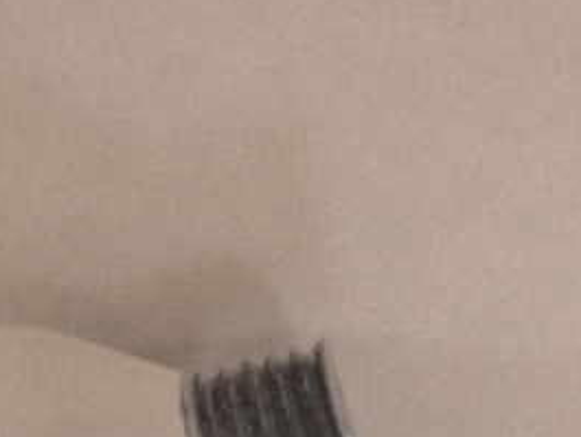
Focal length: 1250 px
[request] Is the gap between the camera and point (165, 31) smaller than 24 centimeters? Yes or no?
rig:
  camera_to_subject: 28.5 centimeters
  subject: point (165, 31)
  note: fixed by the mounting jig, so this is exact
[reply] No.
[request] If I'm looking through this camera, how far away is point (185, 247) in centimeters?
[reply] The depth is 29.2 centimeters.
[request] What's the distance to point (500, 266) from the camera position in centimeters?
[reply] The depth is 29.1 centimeters.
